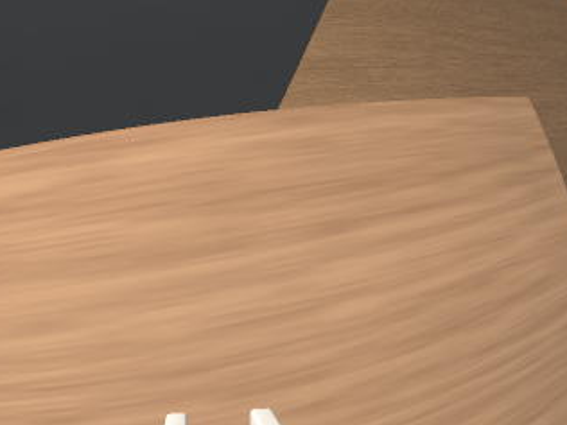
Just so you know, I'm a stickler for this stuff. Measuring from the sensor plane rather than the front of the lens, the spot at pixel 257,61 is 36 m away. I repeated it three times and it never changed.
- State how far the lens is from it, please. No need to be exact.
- 36 m can't be right. It looks like about 0.55 m.
